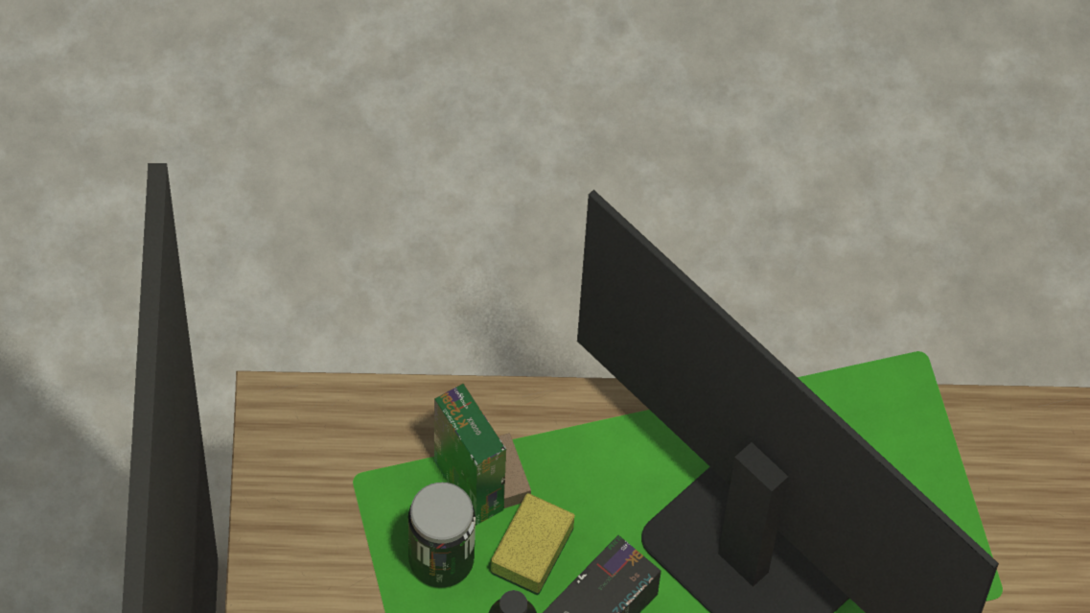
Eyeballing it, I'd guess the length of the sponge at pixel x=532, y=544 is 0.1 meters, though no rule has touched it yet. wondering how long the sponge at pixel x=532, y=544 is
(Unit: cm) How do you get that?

Distance from the camera ≈ 441.7 cm
Endpoints: (512, 583), (553, 505)
Span in pixels = √((553 - 512)² + (583 - 505)²) = 88 px
Focal length ≈ 3950 px
Physical span = distance from the camera × span in pixels / focal length = 441.7 × 88 / 3950 = 9.8 cm
